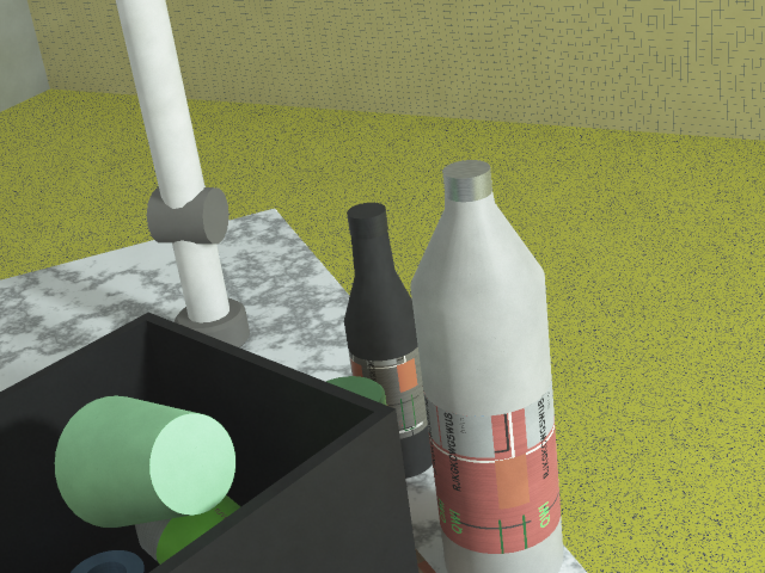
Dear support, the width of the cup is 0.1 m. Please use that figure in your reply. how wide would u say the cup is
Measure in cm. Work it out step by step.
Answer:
Actual size = 10.0 cm (as stated)
So the width is 10.0 cm.
